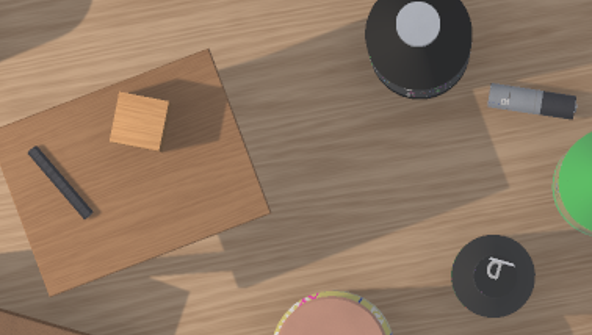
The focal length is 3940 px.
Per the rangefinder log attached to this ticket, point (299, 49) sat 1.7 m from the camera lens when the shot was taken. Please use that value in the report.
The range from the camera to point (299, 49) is 1.7 m.
